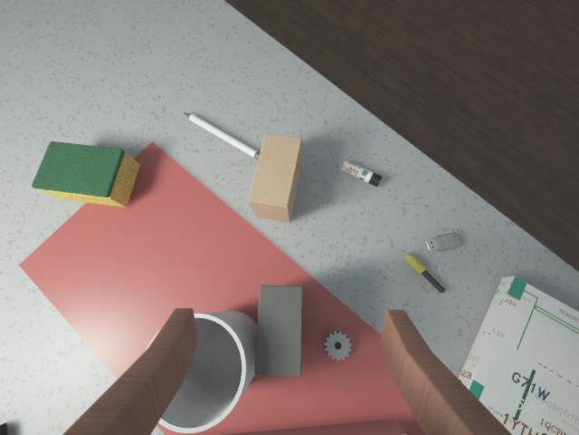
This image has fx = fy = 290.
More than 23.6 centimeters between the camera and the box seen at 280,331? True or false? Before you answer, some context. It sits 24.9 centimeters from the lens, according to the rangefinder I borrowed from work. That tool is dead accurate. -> True.
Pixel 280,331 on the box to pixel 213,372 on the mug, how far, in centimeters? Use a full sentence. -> Measured in 3D, the distance from pixel 280,331 on the box to pixel 213,372 on the mug is 13.4 centimeters.
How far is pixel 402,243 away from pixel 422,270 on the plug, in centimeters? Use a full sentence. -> As the crow flies, pixel 422,270 on the plug to pixel 402,243 is 4.1 centimeters.
